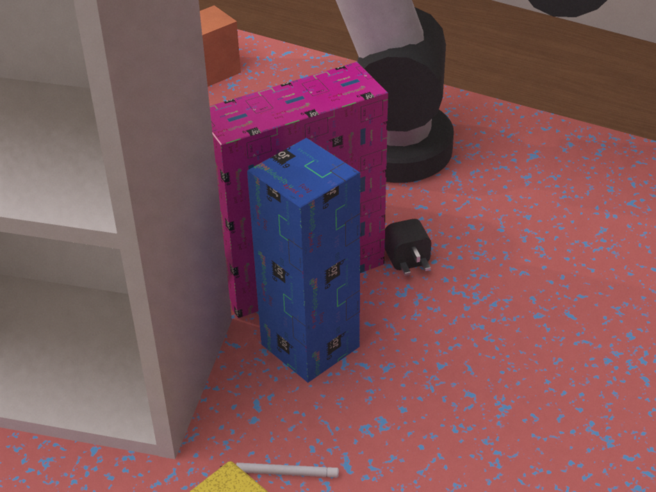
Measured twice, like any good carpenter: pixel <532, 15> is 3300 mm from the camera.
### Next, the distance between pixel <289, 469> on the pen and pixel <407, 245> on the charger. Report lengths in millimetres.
Approximately 284 mm

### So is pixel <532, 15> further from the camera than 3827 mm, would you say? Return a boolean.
False

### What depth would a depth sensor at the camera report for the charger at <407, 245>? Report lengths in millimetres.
Approximately 1152 mm

